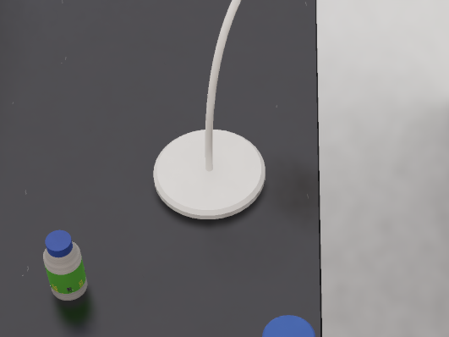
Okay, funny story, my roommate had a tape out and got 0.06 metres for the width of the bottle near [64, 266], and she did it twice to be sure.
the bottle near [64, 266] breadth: 0.06 metres.
